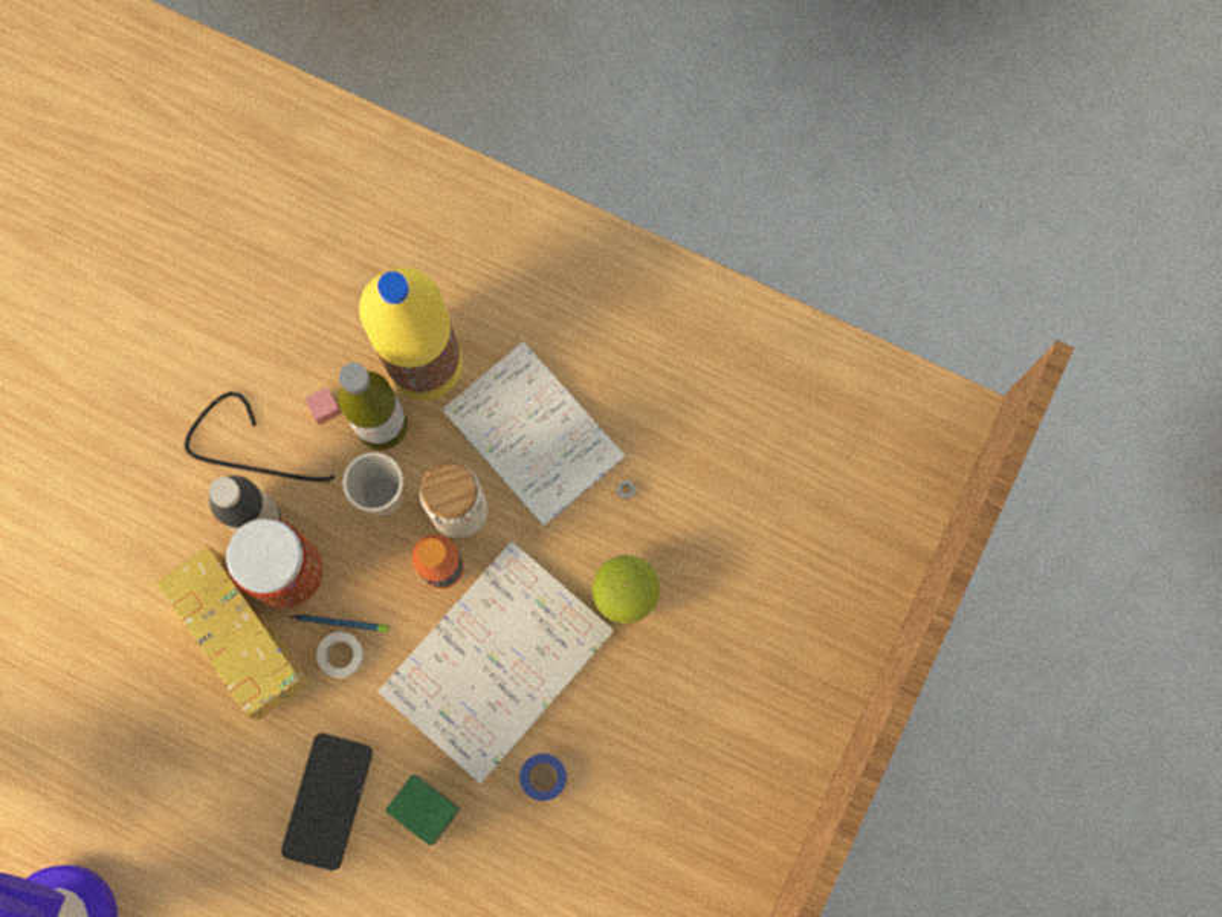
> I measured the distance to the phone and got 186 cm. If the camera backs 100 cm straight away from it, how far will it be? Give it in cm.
286 cm
